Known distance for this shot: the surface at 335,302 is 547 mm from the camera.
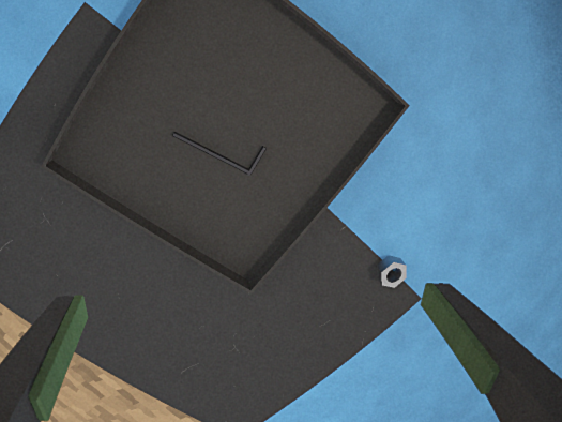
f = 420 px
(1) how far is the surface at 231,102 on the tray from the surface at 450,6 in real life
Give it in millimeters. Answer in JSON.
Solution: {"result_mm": 274}
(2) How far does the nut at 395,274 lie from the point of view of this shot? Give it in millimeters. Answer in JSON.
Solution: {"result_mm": 537}
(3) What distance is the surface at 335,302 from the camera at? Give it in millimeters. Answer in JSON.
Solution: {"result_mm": 547}
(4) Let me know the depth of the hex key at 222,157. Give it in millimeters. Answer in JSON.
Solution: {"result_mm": 430}
